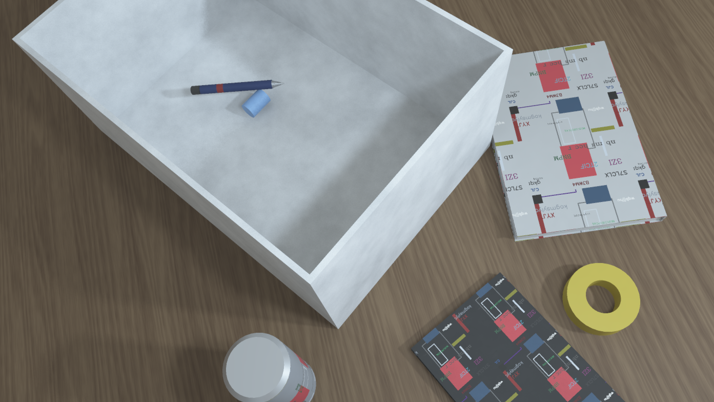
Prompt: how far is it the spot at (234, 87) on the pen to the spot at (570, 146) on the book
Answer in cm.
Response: 37.9

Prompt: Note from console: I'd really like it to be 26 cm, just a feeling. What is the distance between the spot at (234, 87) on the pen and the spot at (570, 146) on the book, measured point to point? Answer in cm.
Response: 37.9

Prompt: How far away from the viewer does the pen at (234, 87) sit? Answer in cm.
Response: 67.5

